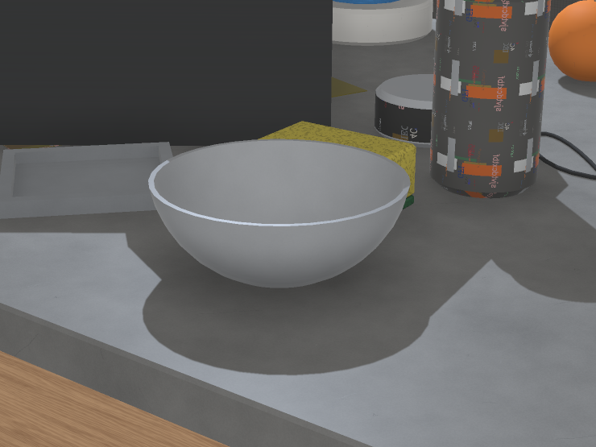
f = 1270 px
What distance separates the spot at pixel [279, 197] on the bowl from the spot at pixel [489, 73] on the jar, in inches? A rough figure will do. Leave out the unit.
6

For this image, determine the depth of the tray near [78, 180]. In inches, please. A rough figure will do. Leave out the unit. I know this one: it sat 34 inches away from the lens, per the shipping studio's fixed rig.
34

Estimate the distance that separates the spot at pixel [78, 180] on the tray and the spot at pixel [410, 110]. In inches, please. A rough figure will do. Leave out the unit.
10

